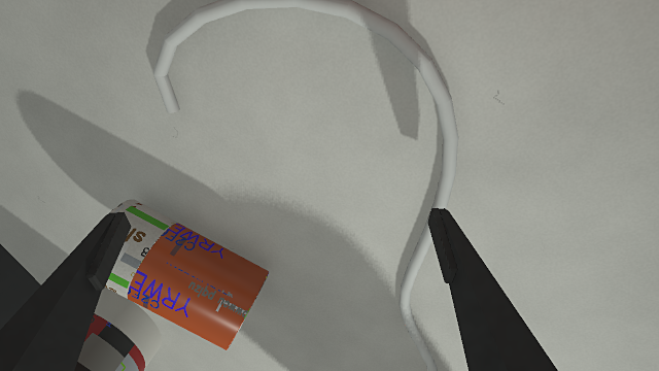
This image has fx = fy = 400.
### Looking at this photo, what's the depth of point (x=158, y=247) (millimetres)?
140 mm

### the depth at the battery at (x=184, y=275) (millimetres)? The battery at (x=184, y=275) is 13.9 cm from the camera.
139 mm

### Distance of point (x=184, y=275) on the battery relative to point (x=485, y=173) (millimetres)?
105 mm

